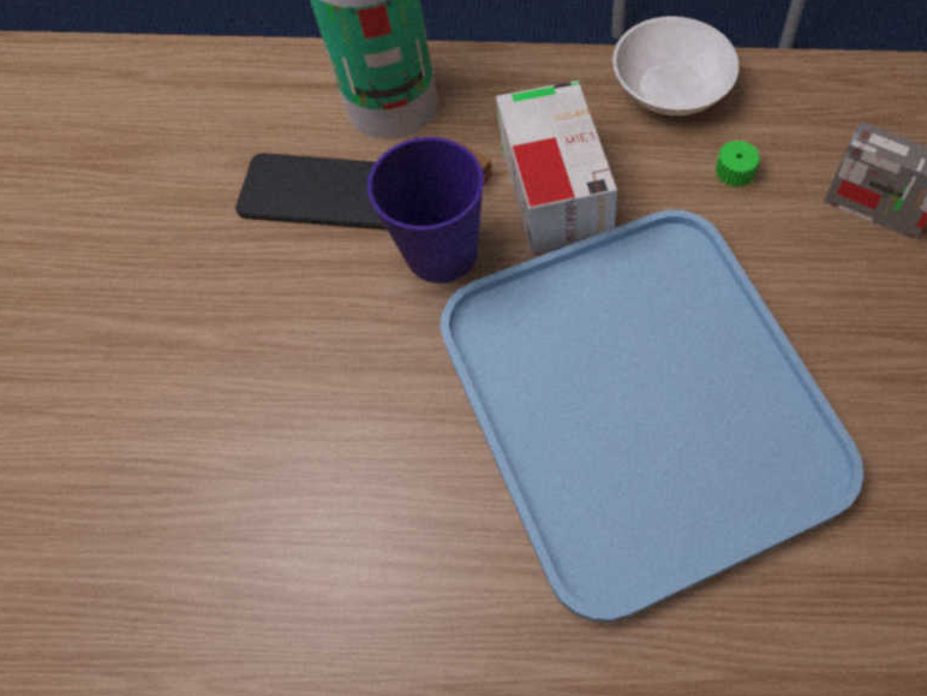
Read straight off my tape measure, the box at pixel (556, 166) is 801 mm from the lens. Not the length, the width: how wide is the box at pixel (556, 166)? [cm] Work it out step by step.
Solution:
Depth = 80.1 cm, as given
Edge pixels: (511, 177), (602, 151)
Size in the image = √((602 - 511)² + (177 - 151)²) = 95 px
Focal length ≈ 870 px
True size = depth × size in the image / focal length = 80.1 × 95 / 870 = 8.7 cm
